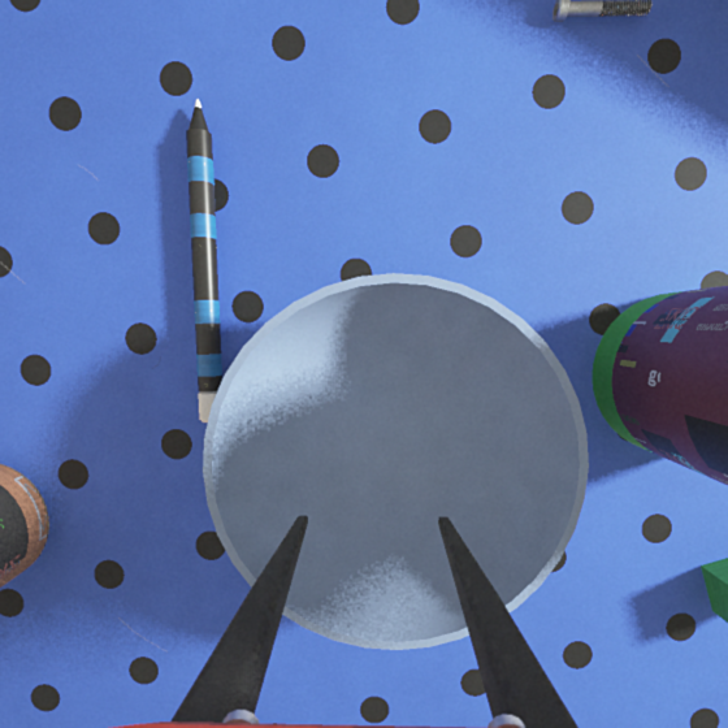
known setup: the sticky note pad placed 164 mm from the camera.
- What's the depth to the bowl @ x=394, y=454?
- 184 mm
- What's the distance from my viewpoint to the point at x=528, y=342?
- 143 mm
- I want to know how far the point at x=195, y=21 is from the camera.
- 173 mm
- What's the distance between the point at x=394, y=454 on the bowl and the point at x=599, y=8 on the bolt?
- 193 mm
